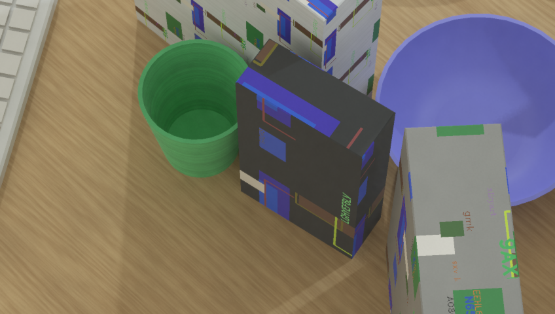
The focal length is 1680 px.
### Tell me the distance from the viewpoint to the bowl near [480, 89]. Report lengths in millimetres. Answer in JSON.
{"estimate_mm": 1219}

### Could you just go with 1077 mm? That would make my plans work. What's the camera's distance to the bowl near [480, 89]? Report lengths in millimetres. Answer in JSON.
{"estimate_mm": 1219}

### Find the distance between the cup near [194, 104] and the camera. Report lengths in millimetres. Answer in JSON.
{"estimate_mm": 1207}

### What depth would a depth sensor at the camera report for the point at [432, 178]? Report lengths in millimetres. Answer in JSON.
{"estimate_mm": 975}

